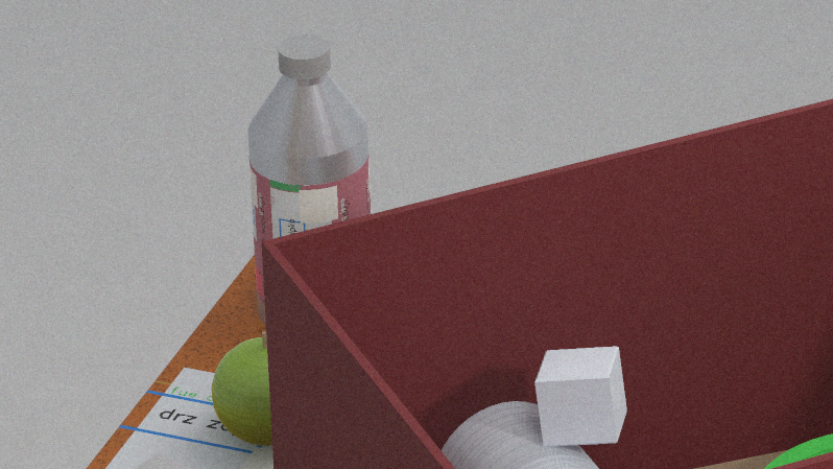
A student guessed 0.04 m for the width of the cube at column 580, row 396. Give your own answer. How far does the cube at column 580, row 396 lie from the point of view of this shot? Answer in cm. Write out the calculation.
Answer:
Physical size ≈ 4.6 cm
Edges: (537, 399), (624, 394)
Size in the image = √((624 − 537)² + (399 − 394)²) = 87 px
Focal length ≈ 4210 px
Depth = focal length × physical size / size in the image = 4210 × 4.6 / 87 = 222.6 cm
